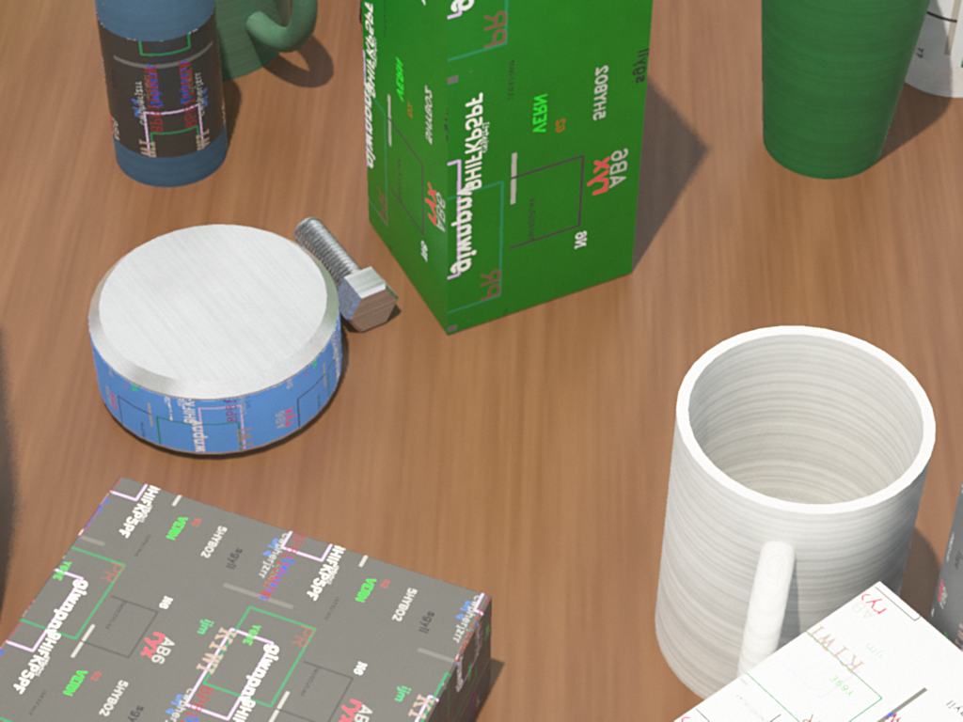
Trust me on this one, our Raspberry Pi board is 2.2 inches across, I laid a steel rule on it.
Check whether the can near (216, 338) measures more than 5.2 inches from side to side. no
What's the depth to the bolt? about 31.6 inches
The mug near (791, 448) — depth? about 27.9 inches
